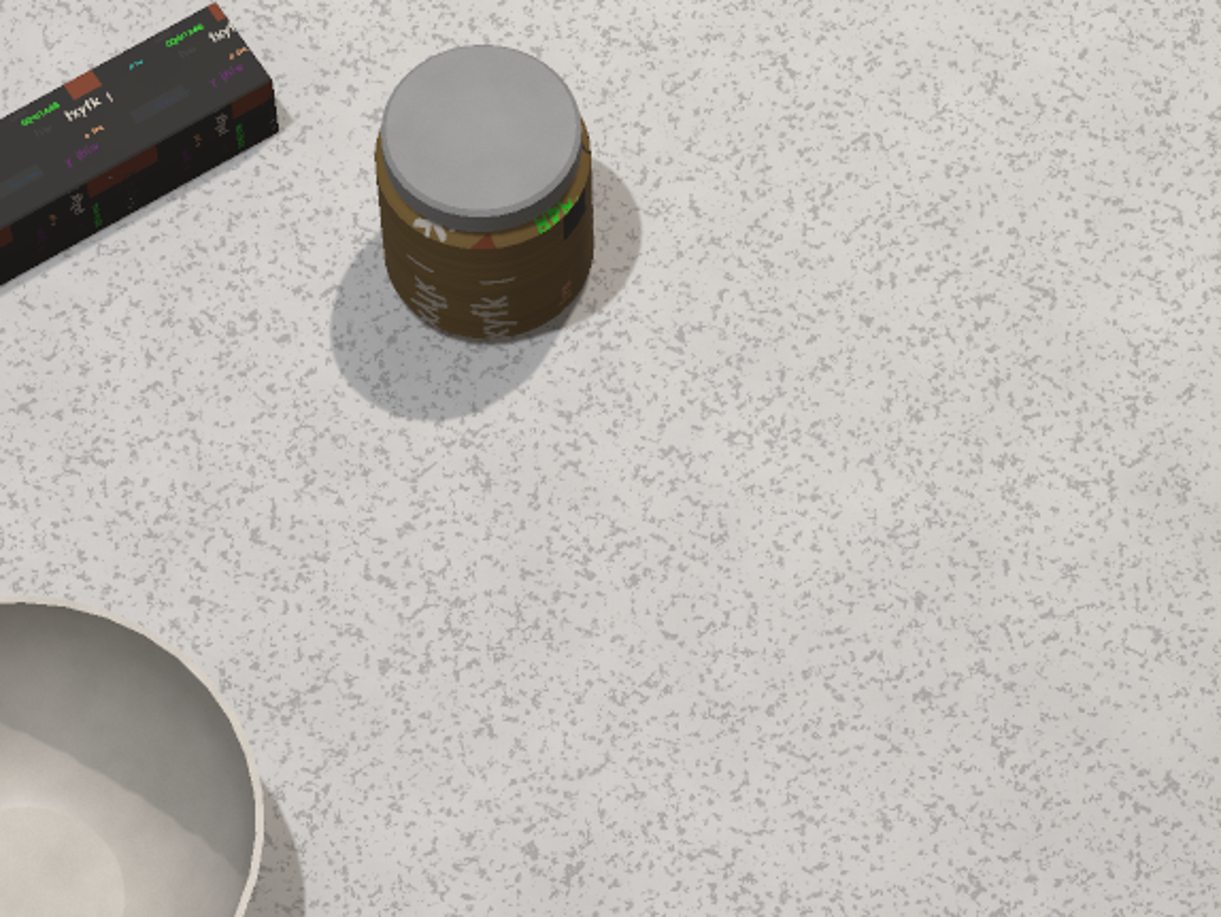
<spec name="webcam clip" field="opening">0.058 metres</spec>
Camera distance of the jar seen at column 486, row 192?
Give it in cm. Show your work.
Actual size ≈ 11.4 cm
Endpoints: (477, 45), (491, 336)
Apparent size = sqrt((491 - 477)^2 + (336 - 45)^2) = 291 px
Focal length ≈ 5730 px
Depth = focal length * actual size / apparent size = 5730 * 11.4 / 291 = 224.5 cm
